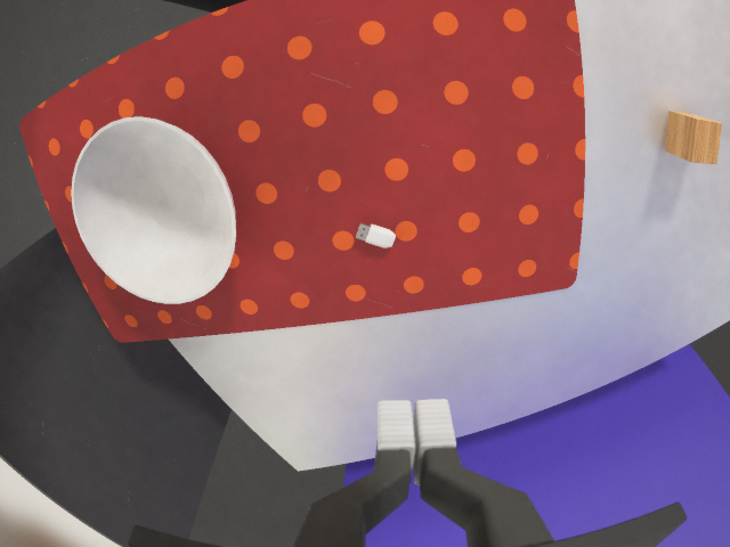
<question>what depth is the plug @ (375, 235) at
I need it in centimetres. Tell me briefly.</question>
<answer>31.5 centimeters.</answer>
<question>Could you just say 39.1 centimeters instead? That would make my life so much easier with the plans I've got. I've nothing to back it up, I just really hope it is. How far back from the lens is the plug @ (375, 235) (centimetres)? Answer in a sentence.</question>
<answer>I'd say 31.5 centimeters.</answer>
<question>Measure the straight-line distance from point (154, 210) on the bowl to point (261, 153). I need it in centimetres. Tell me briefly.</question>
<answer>Just about 12.4 centimeters.</answer>
